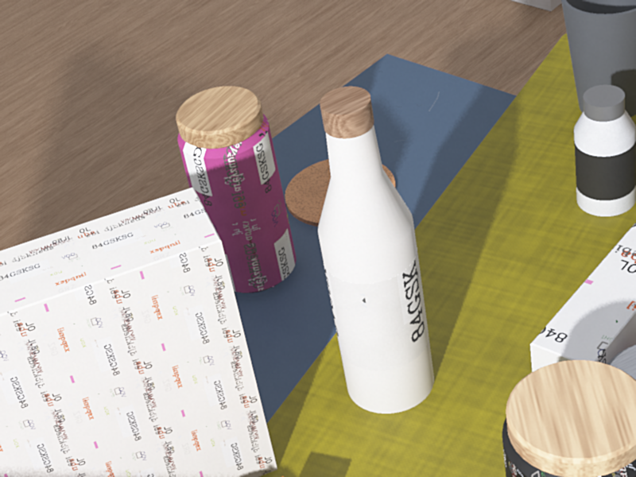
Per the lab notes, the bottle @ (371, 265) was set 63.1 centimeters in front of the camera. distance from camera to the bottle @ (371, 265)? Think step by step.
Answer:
Distance: about 63.1 cm (from the question)
So the depth is 63.1 cm.
